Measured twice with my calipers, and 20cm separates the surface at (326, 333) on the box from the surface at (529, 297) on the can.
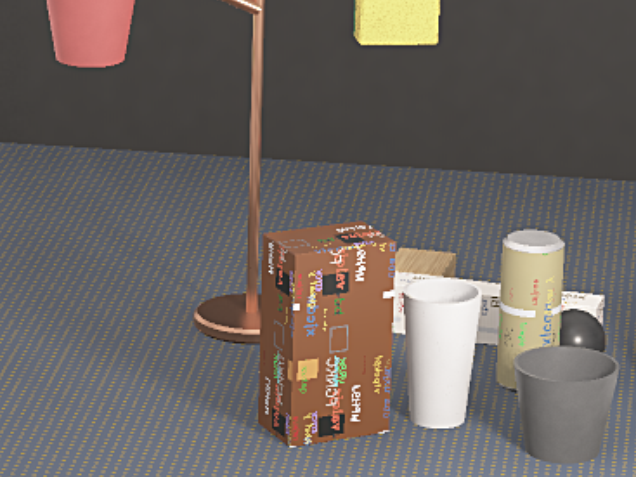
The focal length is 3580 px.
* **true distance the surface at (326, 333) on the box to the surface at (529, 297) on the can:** 20cm
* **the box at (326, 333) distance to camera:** 275cm
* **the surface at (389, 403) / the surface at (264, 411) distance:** 10cm
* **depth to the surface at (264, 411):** 280cm
